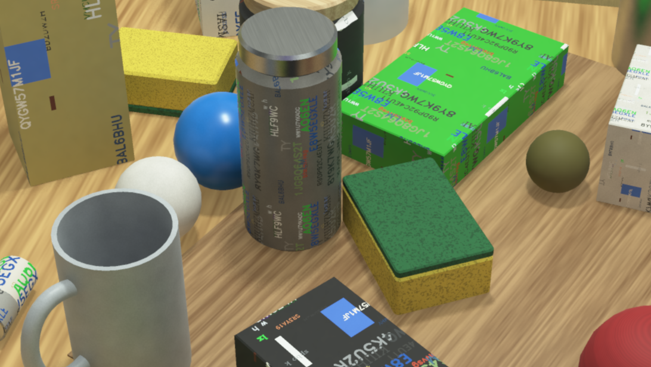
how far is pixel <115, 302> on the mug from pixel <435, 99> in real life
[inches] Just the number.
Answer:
12.3
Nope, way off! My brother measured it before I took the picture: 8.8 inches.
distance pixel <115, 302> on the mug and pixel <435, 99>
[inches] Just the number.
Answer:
8.8
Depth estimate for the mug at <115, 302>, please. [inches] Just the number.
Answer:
18.8
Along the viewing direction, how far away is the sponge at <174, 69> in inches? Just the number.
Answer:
26
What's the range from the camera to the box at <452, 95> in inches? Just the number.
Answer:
25
